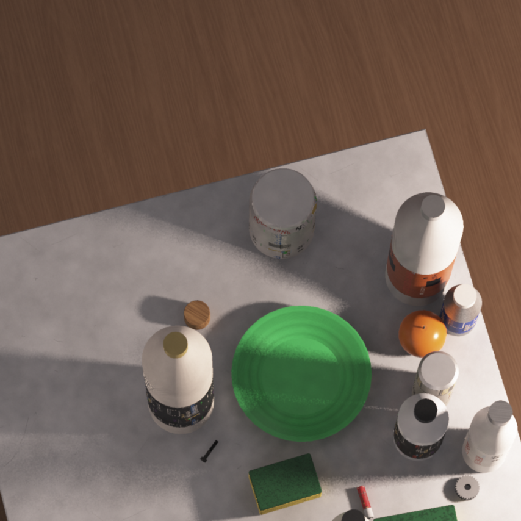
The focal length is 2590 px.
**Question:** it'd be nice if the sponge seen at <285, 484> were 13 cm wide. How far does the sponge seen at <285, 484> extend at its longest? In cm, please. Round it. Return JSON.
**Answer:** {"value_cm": 9}

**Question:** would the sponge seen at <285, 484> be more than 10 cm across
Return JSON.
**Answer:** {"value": false}

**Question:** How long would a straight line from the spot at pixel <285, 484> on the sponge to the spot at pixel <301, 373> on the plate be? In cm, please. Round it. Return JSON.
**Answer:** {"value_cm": 16}

